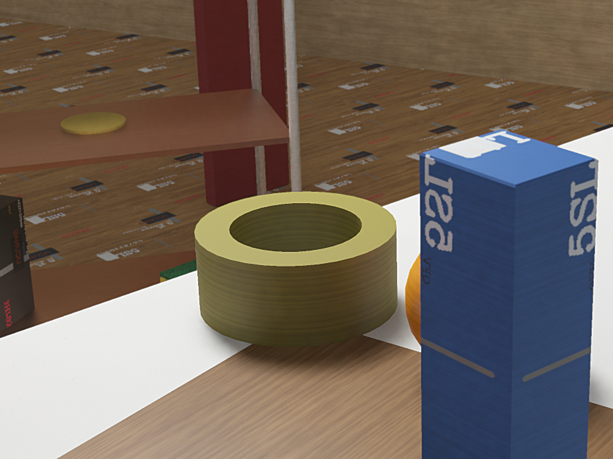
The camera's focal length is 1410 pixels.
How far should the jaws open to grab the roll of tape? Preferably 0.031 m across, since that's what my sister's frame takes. About 0.112 m
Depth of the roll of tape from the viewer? About 0.752 m
